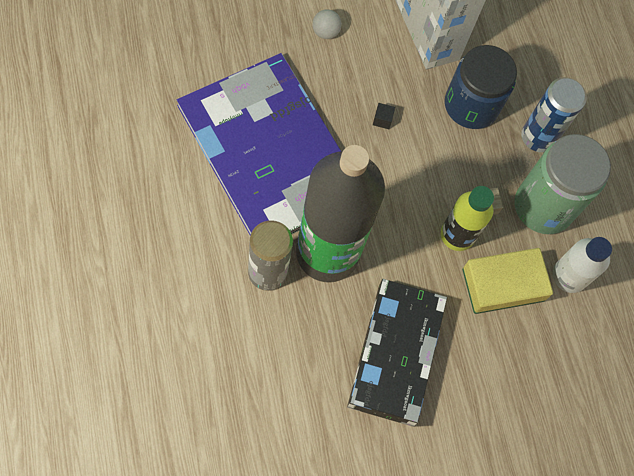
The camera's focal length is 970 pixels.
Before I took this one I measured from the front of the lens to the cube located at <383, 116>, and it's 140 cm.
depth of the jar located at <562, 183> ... 124.3 cm
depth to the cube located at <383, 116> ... 140 cm
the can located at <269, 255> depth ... 119.7 cm
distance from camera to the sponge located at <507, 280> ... 131.7 cm
